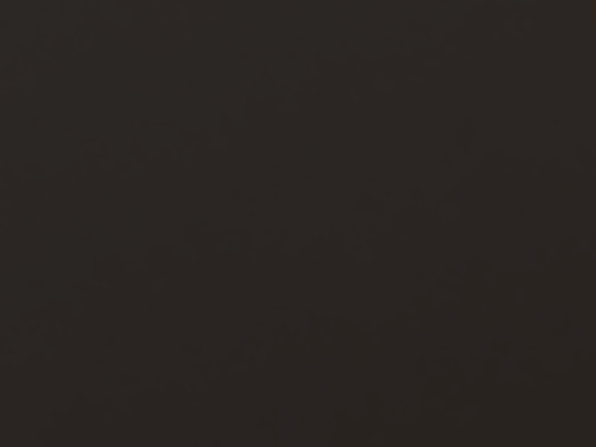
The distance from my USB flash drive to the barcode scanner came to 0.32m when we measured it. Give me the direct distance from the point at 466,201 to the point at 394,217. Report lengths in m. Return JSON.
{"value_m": 0.03}
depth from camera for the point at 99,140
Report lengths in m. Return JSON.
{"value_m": 1.36}
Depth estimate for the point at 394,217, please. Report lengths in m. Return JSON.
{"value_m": 1.31}
